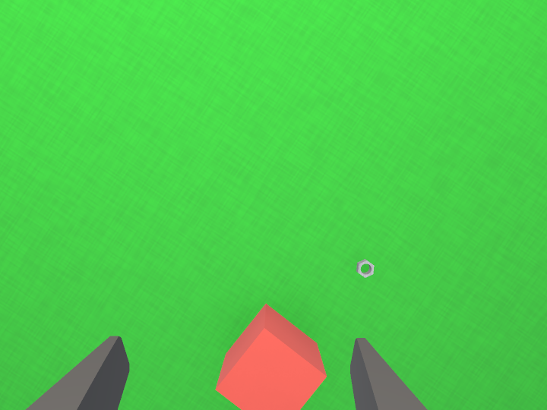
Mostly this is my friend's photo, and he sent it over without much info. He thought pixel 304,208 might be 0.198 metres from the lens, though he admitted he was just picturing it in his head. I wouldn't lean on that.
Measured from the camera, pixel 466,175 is 0.228 metres away.
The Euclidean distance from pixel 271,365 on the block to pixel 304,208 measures 0.094 metres.
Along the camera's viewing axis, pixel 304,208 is 0.228 metres out.
